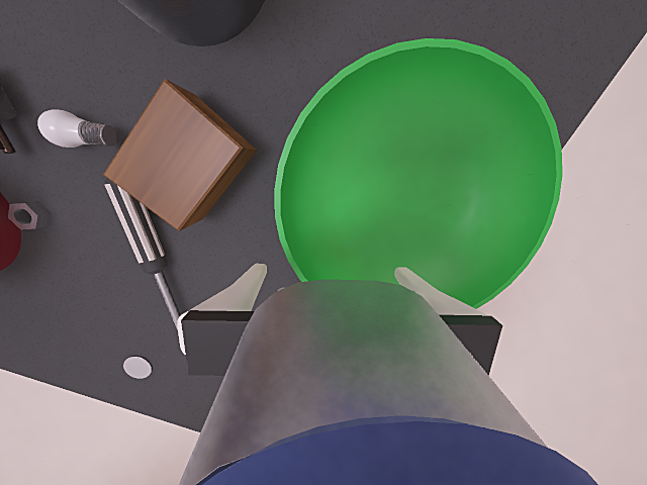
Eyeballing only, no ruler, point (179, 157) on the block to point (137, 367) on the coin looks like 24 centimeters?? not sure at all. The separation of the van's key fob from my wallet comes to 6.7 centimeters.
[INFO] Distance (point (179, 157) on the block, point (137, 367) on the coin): 17.5 centimeters.
